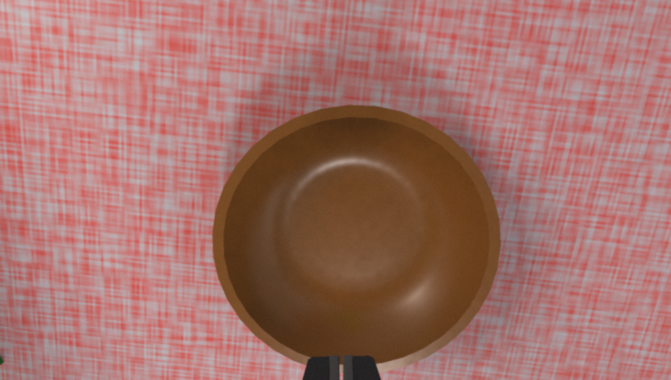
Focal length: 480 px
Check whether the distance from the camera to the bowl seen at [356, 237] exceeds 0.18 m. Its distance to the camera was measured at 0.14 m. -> no
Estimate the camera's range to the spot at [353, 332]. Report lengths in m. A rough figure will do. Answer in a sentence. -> The spot at [353, 332] sits 0.14 m from the camera.
